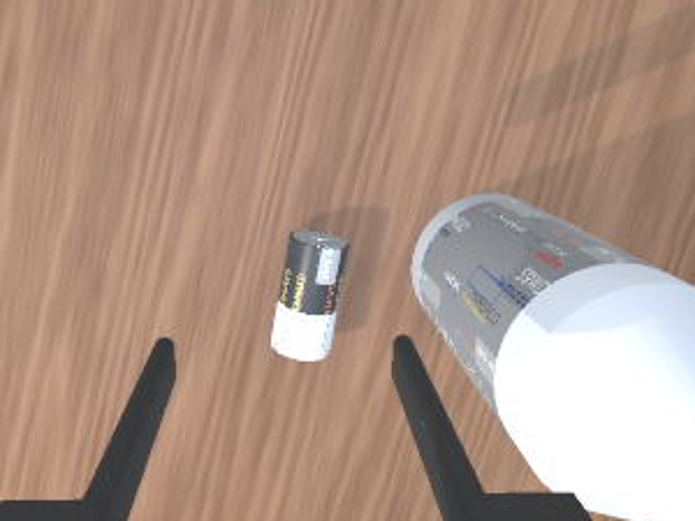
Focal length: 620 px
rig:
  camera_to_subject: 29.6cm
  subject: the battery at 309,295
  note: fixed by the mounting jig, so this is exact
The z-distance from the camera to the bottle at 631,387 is 17.8cm.
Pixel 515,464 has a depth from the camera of 37.5cm.
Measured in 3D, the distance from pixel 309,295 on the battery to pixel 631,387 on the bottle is 15.2cm.
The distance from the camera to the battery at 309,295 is 29.6cm.
